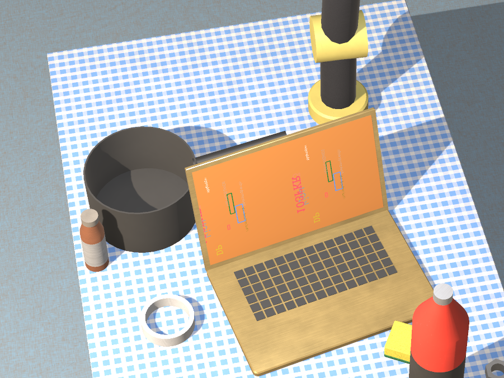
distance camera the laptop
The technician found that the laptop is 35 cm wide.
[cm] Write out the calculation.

Real size ≈ 35.0 cm (given)
Edges: (207, 276), (392, 217)
Apparent size = √((392 - 207)² + (276 - 217)²) = 194 px
Focal length ≈ 1740 px
Distance = focal length · real size / apparent size = 1740 · 35.0 / 194 = 313.9 cm
